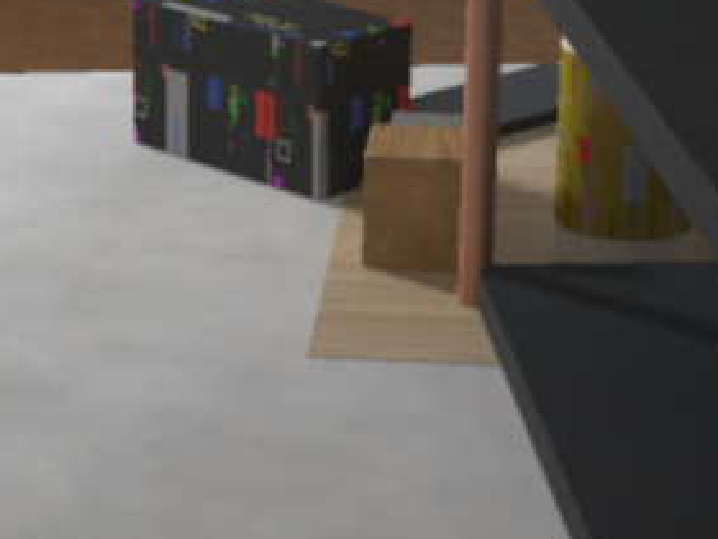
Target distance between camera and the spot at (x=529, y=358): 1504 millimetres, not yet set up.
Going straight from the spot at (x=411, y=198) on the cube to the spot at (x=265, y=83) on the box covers 146 millimetres.
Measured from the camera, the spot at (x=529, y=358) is 1043 millimetres away.
